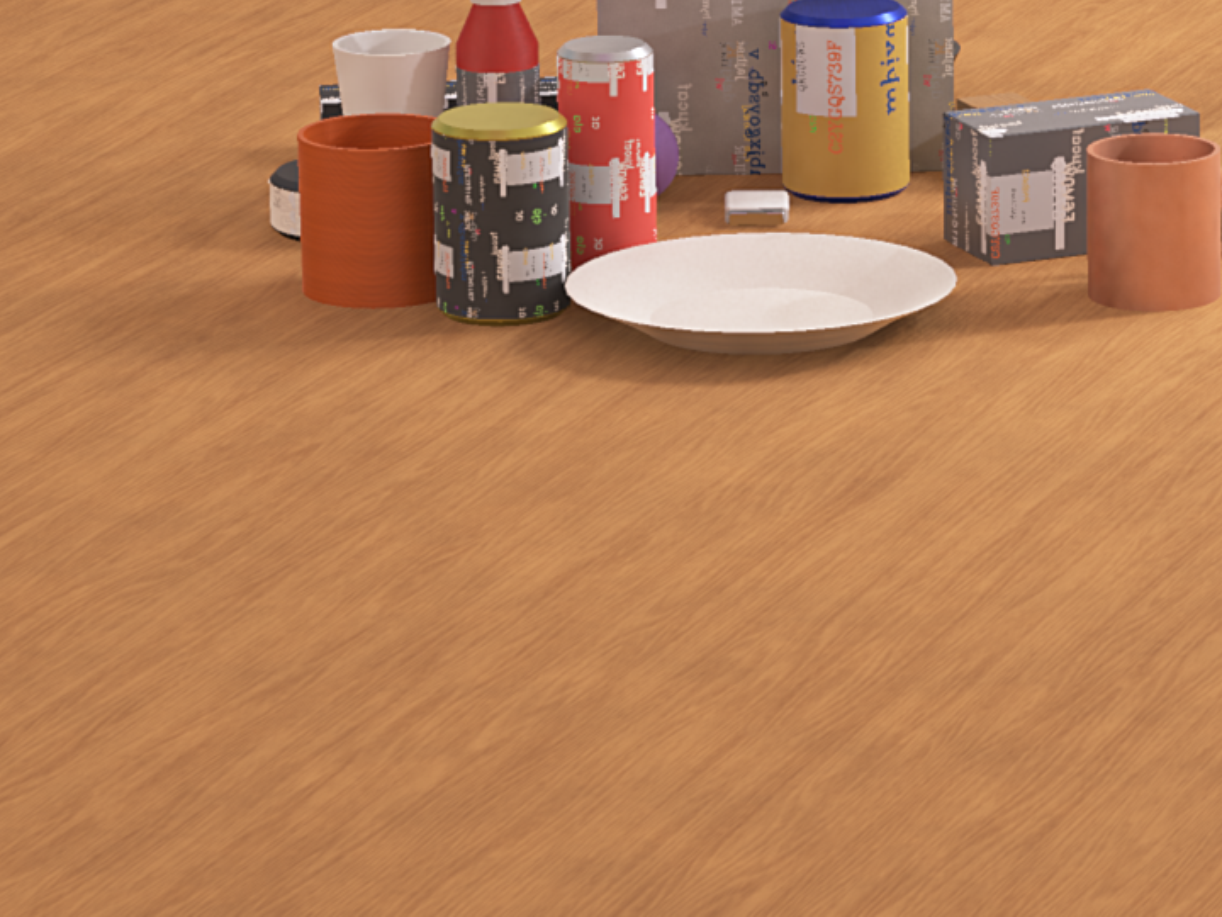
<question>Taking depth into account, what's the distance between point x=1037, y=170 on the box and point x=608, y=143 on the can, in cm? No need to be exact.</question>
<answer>~25cm.</answer>
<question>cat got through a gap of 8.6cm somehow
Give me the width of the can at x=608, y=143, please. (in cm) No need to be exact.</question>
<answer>~5cm.</answer>
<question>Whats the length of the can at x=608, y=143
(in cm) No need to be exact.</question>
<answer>~12cm.</answer>
